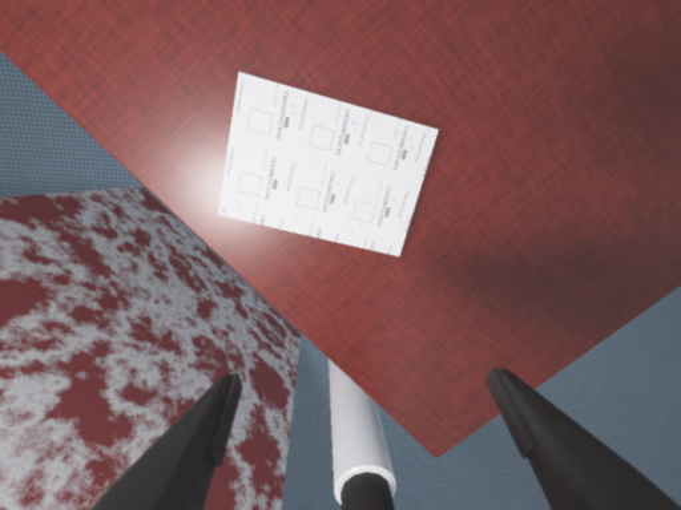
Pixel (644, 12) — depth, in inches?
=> 12.2
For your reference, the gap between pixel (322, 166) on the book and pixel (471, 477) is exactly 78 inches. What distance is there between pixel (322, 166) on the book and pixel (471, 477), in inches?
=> 78
